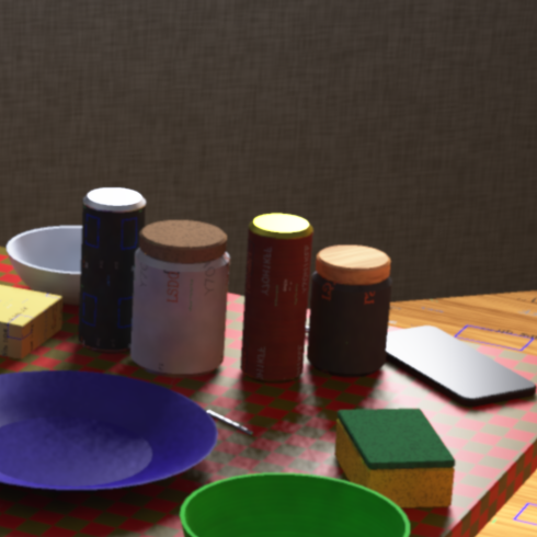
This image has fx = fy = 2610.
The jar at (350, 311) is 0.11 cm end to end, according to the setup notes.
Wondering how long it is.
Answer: It looks closer to 0.11 m, so I'd double-check that 0.11 cm.
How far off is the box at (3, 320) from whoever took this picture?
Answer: 2.21 m
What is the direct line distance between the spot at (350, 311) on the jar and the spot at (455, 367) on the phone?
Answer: 0.11 m
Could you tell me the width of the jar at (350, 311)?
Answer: 0.06 m
